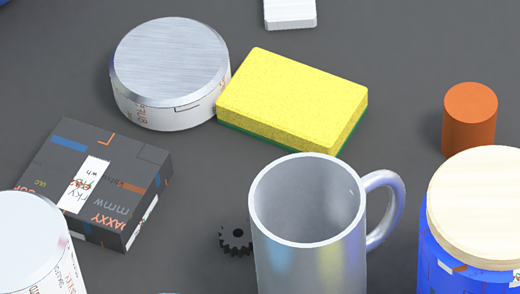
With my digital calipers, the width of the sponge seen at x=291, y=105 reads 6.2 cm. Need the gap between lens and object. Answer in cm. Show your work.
True span = 6.2 cm, as given
Edges: (276, 146), (306, 65)
Apparent span = √((306 − 276)² + (146 − 65)²) = 86 px
Focal length ≈ 1470 px
Depth = focal length × true span / apparent span = 1470 × 6.2 / 86 = 106.0 cm
